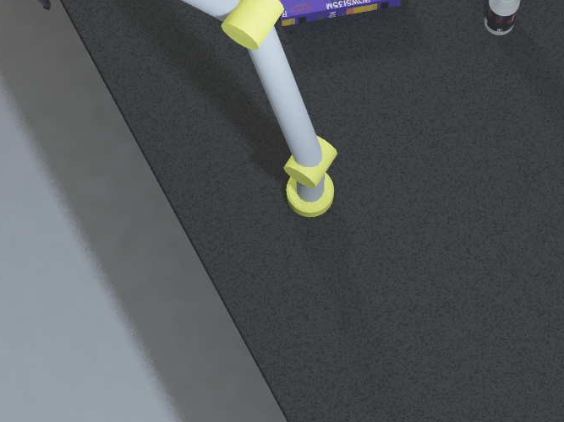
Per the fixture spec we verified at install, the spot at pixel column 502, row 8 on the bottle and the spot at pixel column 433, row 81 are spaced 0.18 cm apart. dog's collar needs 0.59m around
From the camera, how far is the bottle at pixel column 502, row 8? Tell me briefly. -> Roughly 3.28m from the viewpoint.
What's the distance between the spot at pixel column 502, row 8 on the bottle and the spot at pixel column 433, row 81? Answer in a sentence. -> I think there's been a mix-up: it looks like 0.18m, not 0.18 cm.
